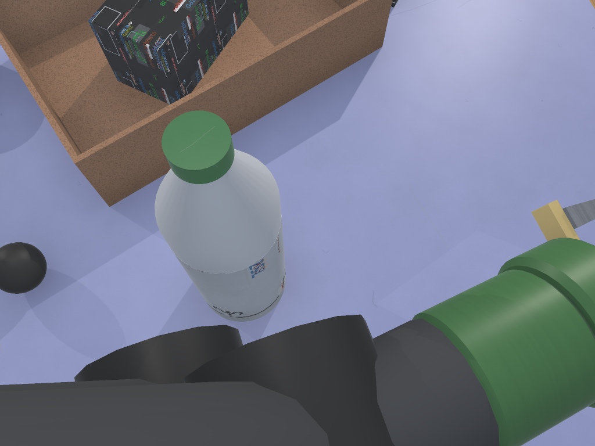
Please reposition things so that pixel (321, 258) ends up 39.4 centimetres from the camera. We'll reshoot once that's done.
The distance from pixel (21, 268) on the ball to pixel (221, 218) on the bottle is 21.7 centimetres.
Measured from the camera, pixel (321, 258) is 42.4 centimetres away.
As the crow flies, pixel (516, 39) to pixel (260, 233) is 38.9 centimetres.
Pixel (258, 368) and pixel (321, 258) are 23.4 centimetres apart.
